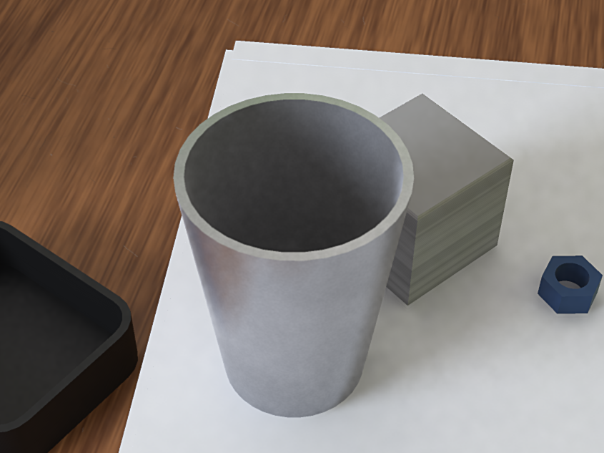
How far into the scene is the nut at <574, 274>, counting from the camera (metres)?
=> It's 0.41 m away.
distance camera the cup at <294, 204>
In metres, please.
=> Its depth is about 0.37 m.
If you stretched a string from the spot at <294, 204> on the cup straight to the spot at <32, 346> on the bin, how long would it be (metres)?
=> It comes to 0.566 m.
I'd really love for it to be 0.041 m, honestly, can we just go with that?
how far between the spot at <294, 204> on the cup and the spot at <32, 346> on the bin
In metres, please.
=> They're about 0.566 m apart.
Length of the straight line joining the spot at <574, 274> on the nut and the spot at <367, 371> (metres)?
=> Just about 0.088 m.
